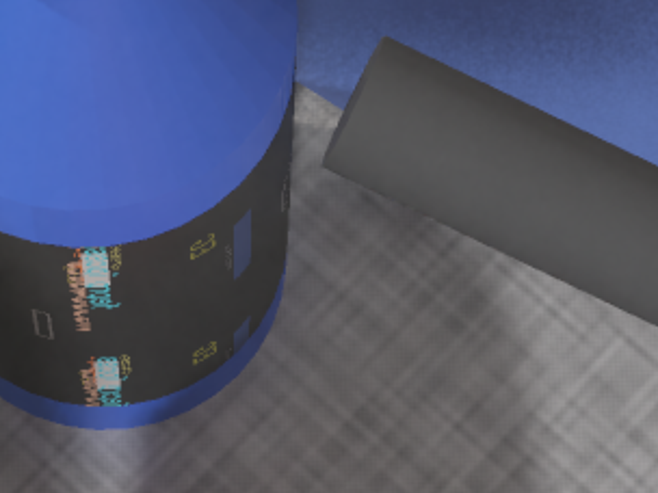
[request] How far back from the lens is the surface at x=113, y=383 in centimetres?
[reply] Roughly 61.6 cm from the viewpoint.
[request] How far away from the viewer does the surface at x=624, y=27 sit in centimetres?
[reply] Around 66.5 cm.
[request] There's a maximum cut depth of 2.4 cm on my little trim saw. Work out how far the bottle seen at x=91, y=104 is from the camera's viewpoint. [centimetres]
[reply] Estimated at 52 cm.
